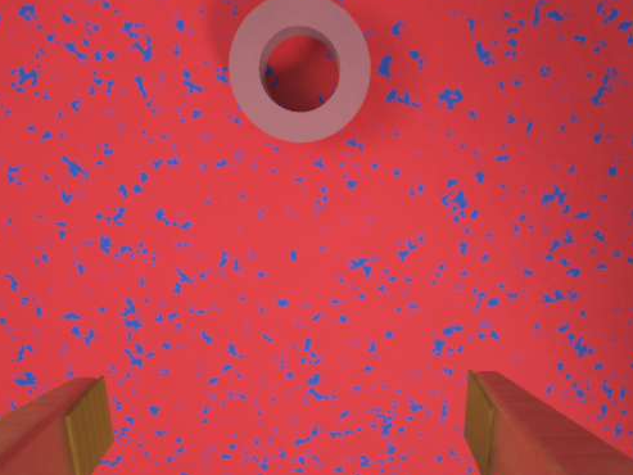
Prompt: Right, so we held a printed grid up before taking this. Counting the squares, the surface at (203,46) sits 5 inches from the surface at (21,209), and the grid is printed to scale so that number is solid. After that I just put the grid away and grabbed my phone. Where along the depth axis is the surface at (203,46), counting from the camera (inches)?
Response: About 9 inches

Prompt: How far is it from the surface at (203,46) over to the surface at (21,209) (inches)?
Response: 5 inches

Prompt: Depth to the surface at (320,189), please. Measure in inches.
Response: About 9 inches

